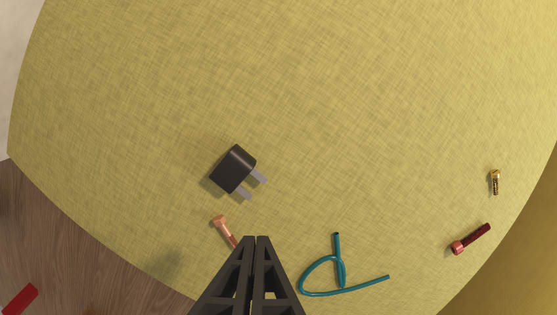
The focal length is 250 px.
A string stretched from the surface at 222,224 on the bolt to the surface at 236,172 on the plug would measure 2.5 inches.
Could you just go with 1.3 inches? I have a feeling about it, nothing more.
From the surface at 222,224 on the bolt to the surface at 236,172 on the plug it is 2.5 inches.
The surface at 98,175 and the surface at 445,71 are 15.8 inches apart.
